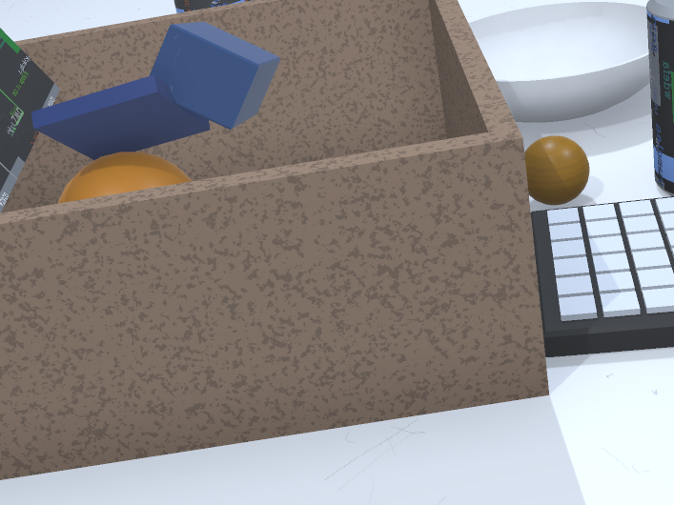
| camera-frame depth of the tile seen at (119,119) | 57cm |
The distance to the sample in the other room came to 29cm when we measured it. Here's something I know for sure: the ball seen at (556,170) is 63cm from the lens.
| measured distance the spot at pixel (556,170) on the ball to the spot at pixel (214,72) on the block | 20cm |
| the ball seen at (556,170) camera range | 63cm |
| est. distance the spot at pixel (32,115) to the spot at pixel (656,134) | 34cm |
